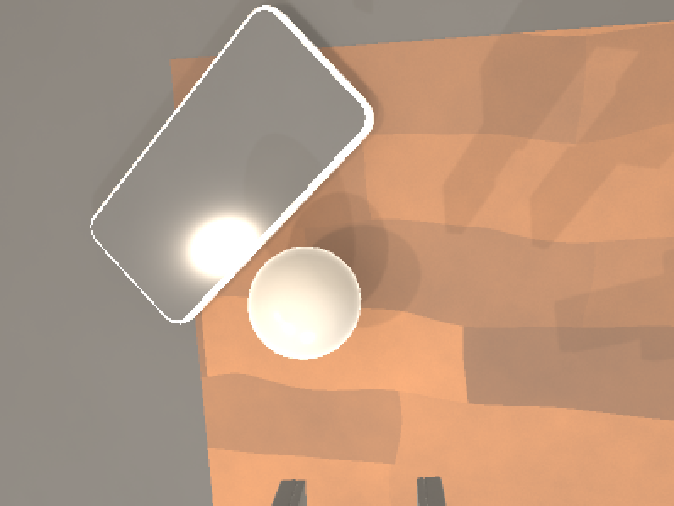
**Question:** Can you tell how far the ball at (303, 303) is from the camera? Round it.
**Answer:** About 0.19 m.

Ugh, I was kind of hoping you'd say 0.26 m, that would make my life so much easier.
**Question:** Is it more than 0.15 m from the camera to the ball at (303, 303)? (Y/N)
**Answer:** Y

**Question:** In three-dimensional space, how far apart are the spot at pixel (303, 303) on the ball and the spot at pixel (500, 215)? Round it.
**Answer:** 0.09 m or so.

